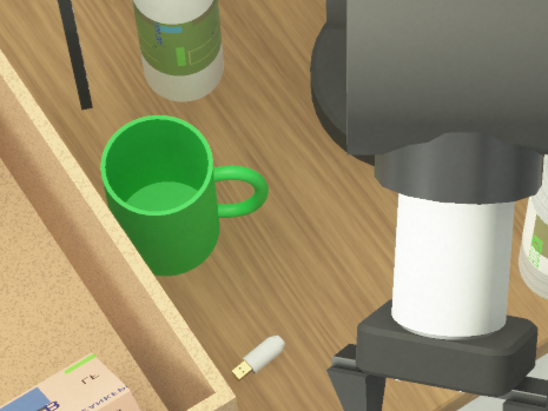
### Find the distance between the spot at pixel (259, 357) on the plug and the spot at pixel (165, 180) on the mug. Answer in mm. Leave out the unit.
157

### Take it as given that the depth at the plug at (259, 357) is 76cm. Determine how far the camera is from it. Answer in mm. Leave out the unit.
760

